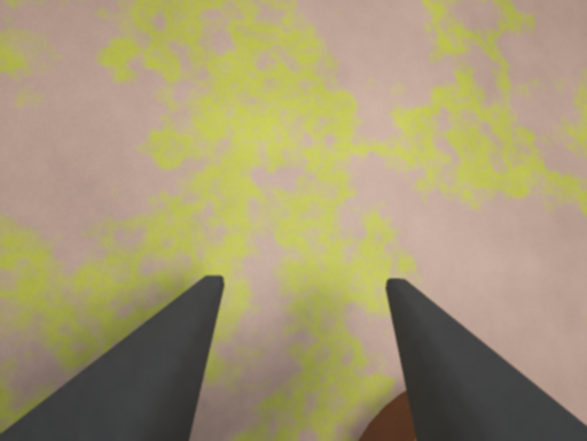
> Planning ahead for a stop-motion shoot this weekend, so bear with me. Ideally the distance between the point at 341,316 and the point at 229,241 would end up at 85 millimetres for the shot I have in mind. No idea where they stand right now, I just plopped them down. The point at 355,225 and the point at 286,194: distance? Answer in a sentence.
Taking depth into account, the point at 355,225 and the point at 286,194 are 31 millimetres apart.
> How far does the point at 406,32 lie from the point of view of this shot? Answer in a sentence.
Along the camera's viewing axis, the point at 406,32 is 166 millimetres out.
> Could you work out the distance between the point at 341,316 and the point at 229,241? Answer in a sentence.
Going straight from the point at 341,316 to the point at 229,241 covers 51 millimetres.
